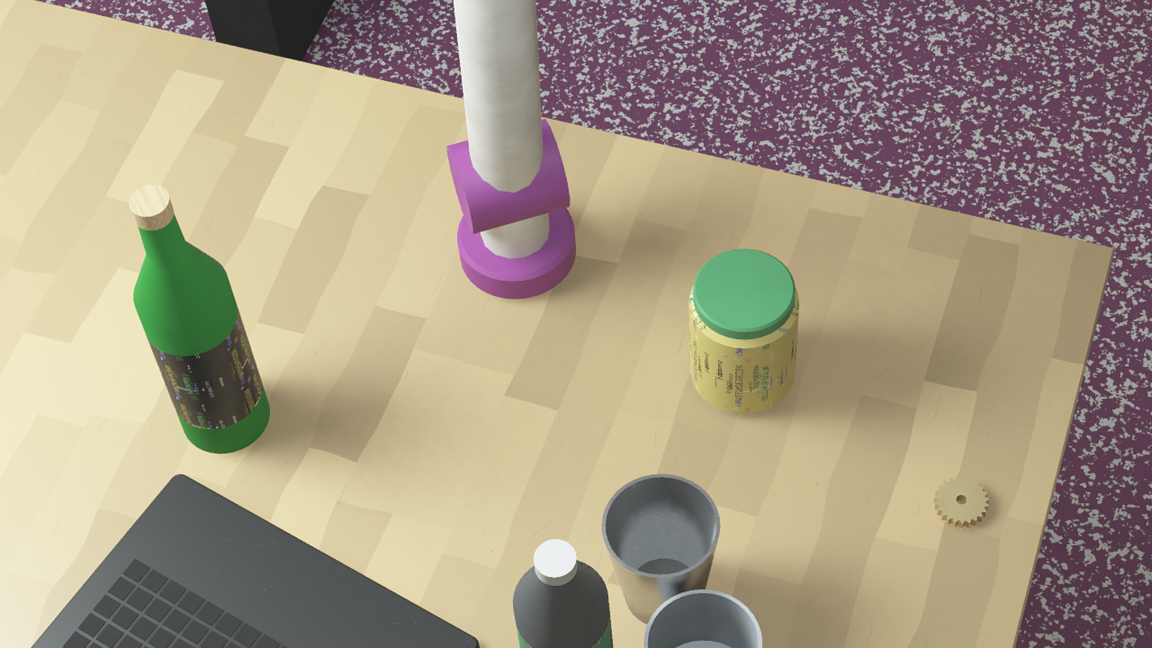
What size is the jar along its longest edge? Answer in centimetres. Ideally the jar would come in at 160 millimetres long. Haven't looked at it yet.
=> 14 cm.
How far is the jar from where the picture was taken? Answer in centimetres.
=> Roughly 171 cm.
